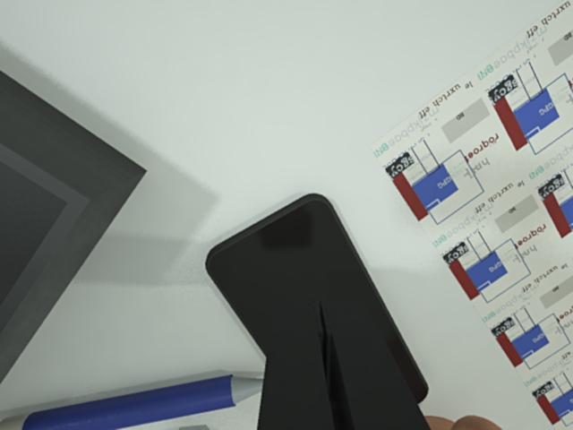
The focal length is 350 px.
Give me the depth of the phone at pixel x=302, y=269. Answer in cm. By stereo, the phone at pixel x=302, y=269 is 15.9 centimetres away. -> 15.9
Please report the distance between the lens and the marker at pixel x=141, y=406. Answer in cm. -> 16.5
